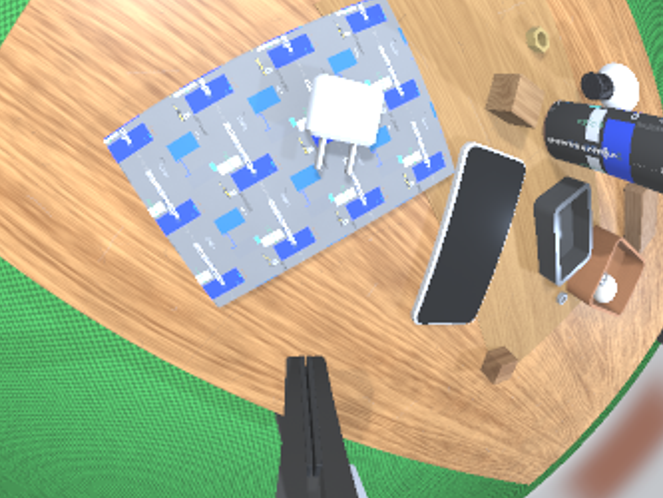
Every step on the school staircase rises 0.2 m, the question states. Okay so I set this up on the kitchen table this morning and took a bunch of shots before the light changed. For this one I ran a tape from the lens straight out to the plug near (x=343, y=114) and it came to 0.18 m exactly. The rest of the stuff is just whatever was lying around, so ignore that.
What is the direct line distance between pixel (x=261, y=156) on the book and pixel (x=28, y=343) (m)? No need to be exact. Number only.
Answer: 1.15
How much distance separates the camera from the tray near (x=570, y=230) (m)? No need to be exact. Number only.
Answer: 0.31
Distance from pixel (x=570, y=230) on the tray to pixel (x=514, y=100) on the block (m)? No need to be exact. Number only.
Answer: 0.18
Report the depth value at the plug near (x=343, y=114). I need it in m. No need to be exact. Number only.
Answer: 0.18
